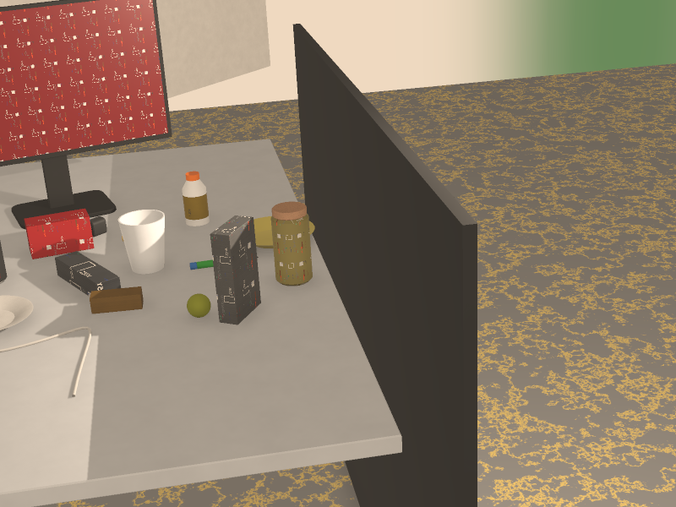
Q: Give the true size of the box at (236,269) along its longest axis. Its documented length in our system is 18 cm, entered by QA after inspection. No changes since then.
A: 18 cm end to end.
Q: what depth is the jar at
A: The camera is 187 cm from the jar.
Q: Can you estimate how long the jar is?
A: It's 16 cm long.
